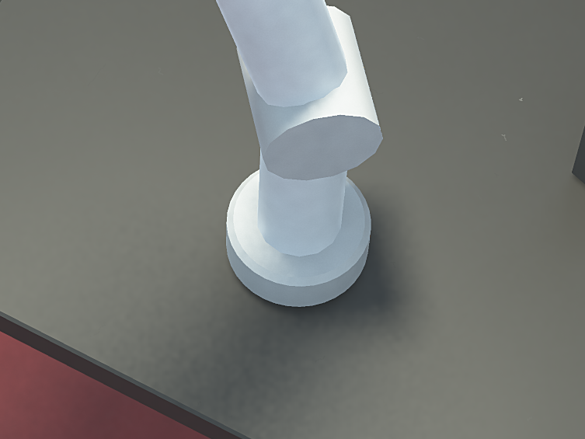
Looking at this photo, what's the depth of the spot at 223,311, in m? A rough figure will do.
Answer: 1.4 m
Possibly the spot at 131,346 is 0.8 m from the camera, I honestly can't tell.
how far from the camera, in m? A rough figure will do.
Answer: 1.4 m
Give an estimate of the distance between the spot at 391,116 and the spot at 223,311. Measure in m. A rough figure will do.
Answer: 0.2 m
